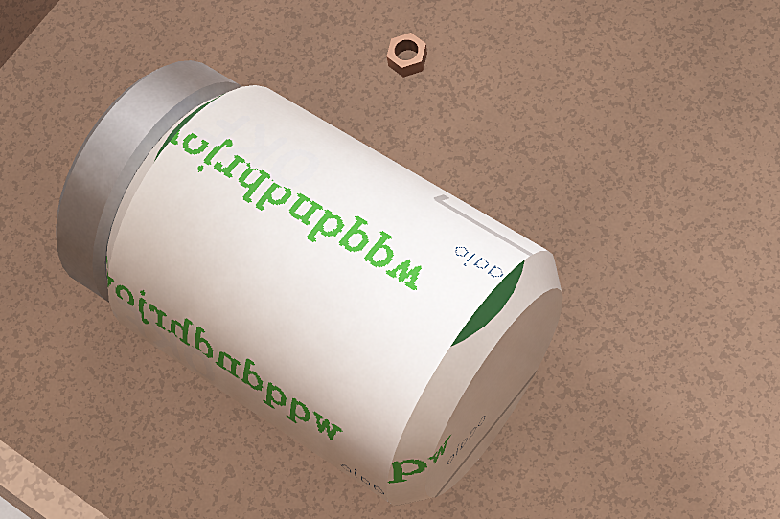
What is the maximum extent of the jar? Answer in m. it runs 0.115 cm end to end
That 0.115 cm doesn't fit this picture. I'd estimate 0.115 metres.
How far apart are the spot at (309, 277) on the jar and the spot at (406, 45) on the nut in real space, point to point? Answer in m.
About 0.115 metres.
